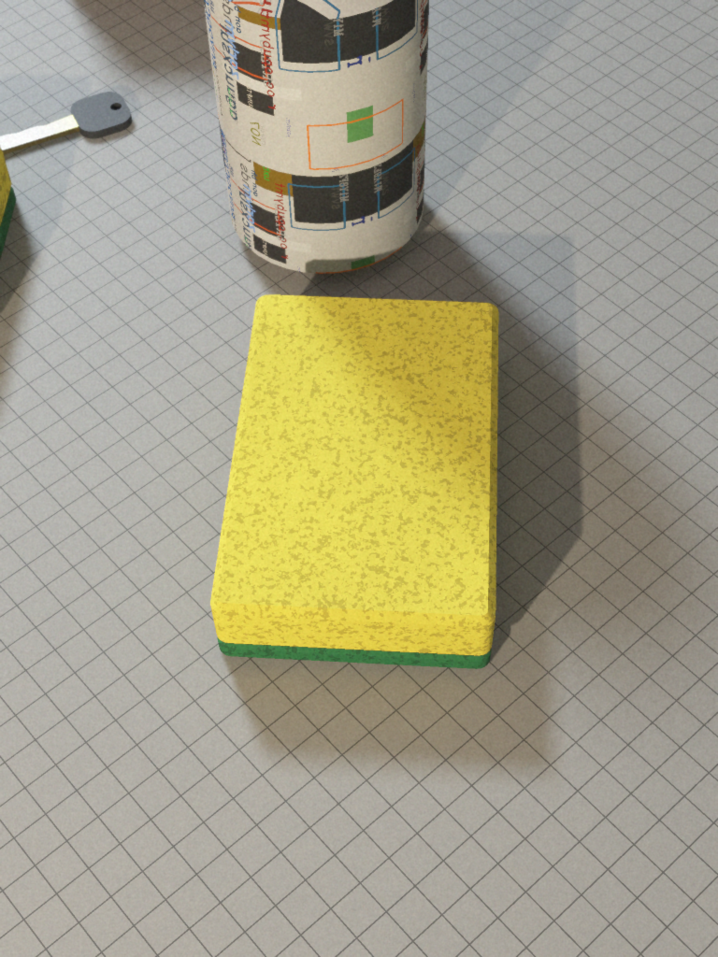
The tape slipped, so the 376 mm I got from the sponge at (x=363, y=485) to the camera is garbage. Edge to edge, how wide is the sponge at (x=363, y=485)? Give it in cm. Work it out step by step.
Depth ~ 35.8 cm
Endpoints: (230, 473), (497, 486)
Size in pixels = sqrt((497 - 230)**2 + (486 - 473)**2) = 267 px
Focal length ~ 1370 px
True size = depth * size in pixels / focal length = 35.8 * 267 / 1370 = 7.0 cm
